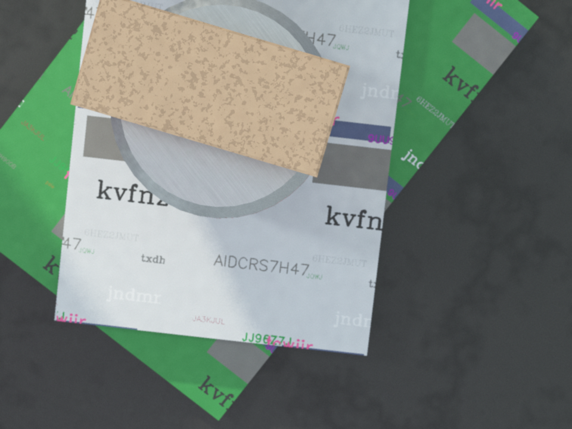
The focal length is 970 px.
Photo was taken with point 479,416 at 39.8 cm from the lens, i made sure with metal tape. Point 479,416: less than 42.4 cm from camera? yep
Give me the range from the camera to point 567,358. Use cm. 39.7 cm
